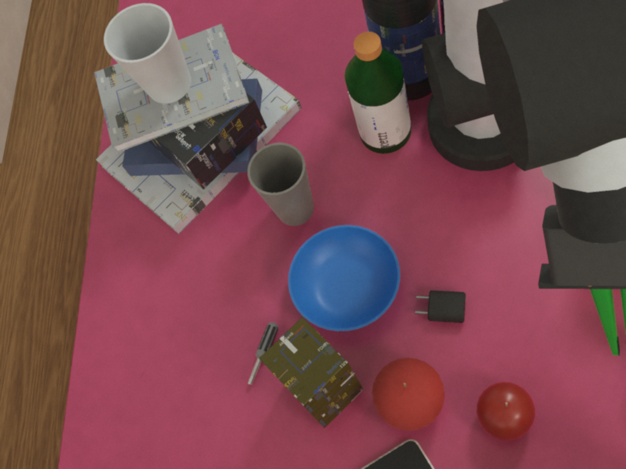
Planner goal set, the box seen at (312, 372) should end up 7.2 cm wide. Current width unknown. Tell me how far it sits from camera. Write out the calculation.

Actual size: about 6.2 cm
Edges: (291, 393), (335, 350)
Apparent size = sqrt((335 - 291)^2 + (393 - 350)^2) = 62 px
Focal length: about 830 px
Distance from the camera = focal length * actual size / apparent size = 830 * 6.2 / 62 = 83.0 cm
